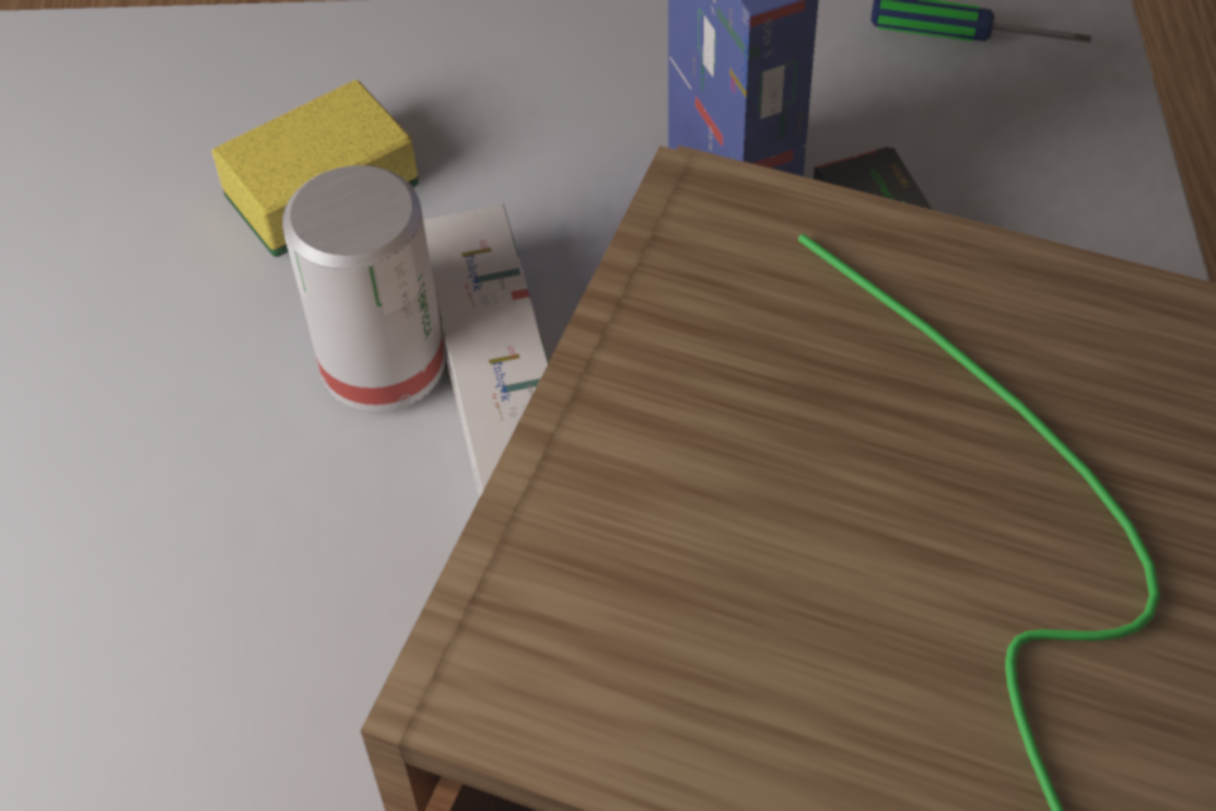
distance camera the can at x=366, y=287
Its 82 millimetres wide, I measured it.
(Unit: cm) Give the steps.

True span = 8.2 cm (from the question)
Edge pixels: (303, 304), (431, 273)
Span in the image = sqrt((431 - 303)^2 + (304 - 273)^2) = 132 px
Focal length: about 1780 px
Depth = focal length * true span / span in the image = 1780 * 8.2 / 132 = 110.6 cm
